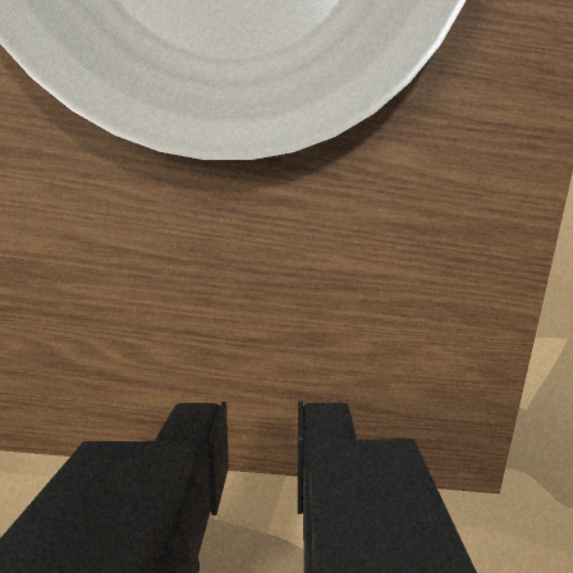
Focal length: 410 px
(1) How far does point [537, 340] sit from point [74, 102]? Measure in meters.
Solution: 0.218 m
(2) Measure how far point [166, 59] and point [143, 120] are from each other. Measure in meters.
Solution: 0.028 m
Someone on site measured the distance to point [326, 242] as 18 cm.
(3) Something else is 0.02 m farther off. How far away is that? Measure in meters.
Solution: 0.2 m
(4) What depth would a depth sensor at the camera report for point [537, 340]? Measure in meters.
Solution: 0.187 m
